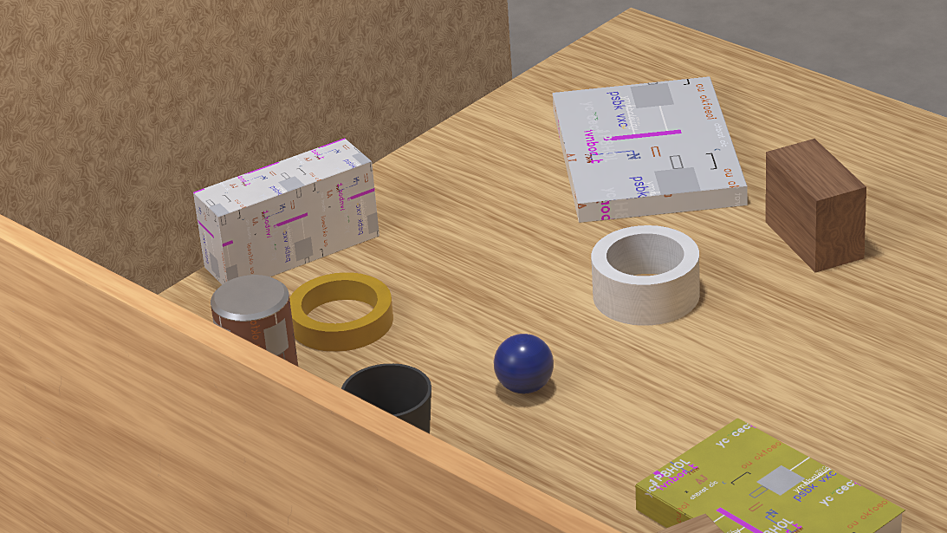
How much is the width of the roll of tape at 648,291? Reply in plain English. Around 10 cm across.
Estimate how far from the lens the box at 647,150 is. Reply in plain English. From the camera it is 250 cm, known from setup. 250 cm from the camera.
